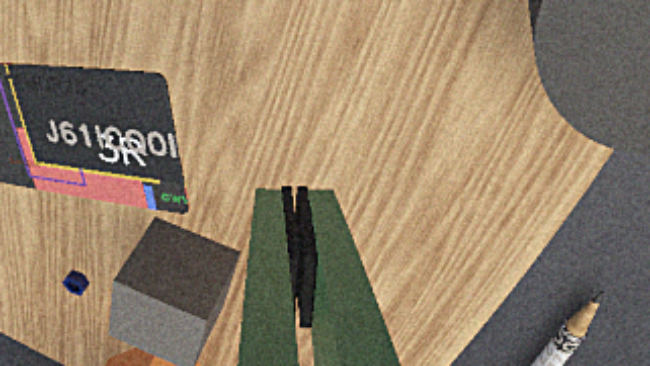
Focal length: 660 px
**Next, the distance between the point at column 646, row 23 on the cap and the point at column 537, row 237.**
About 0.084 metres.

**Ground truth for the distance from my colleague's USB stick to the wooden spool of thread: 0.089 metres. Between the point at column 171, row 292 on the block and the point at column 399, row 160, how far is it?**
About 0.083 metres.

